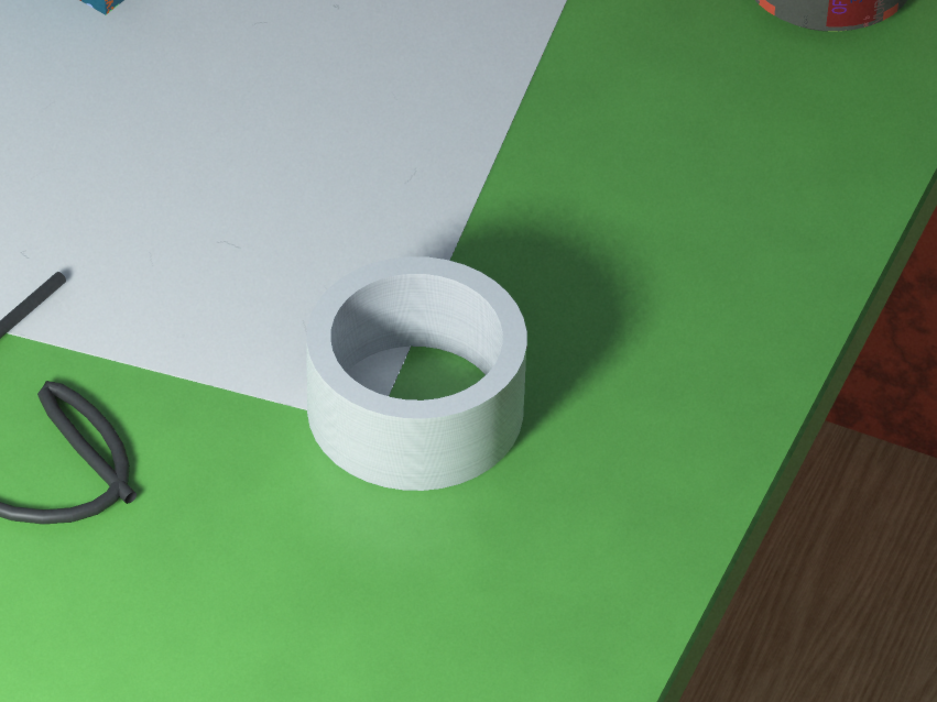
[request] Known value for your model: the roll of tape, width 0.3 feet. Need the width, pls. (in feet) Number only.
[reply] 0.3
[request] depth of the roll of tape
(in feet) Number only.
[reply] 5.9
